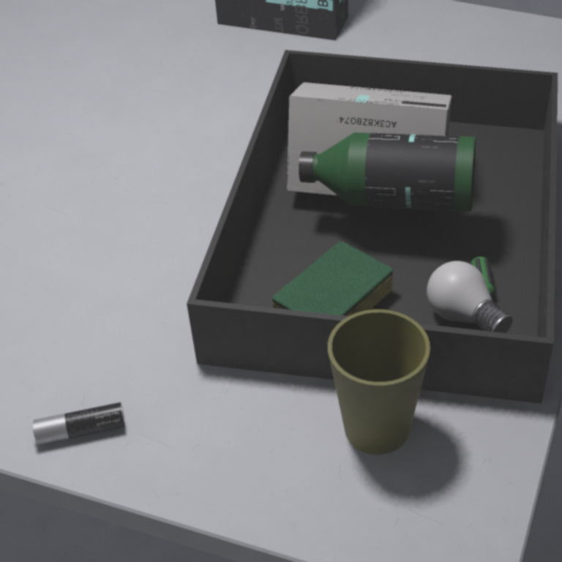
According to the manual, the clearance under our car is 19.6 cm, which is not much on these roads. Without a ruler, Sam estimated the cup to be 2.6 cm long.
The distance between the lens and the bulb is 87.6 cm.
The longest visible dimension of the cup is 11.4 cm.
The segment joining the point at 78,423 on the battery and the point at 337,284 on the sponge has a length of 25.2 cm.
